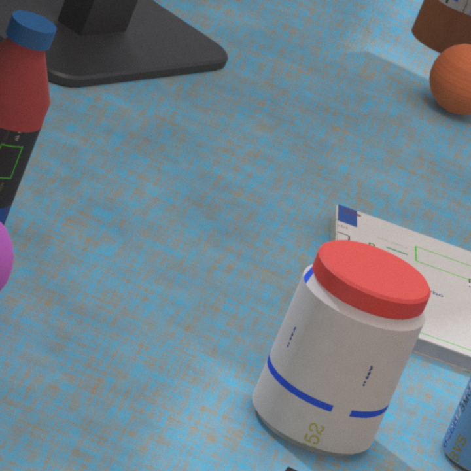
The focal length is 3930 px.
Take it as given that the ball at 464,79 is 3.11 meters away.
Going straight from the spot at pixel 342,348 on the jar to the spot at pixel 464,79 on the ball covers 0.69 meters.
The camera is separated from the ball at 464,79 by 3.11 meters.
